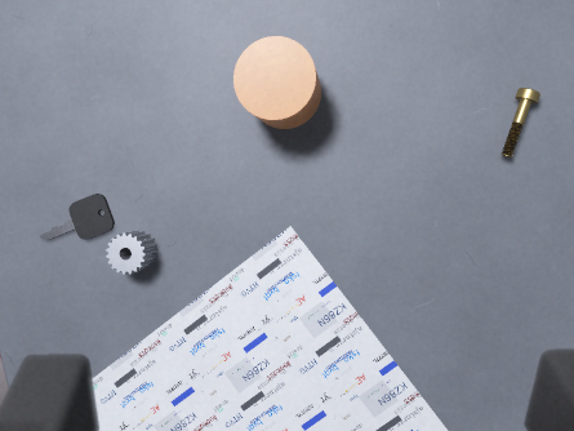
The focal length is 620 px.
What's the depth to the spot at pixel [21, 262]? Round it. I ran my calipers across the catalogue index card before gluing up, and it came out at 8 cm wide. Roughly 37 cm.
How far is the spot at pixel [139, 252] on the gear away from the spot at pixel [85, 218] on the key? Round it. Just about 5 cm.
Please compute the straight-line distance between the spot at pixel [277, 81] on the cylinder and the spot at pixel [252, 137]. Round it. Around 6 cm.
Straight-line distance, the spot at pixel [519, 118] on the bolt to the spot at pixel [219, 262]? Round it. Approximately 18 cm.
